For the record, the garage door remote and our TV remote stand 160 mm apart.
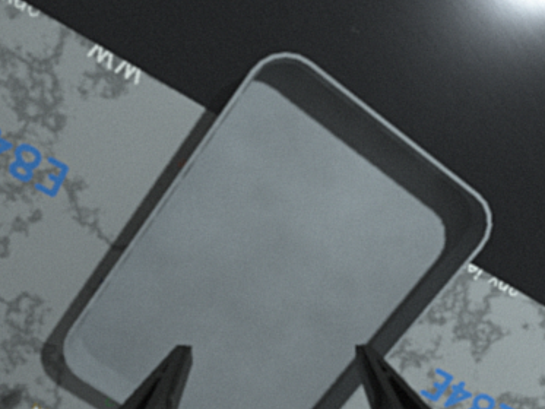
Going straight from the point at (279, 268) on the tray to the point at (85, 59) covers 175 mm.
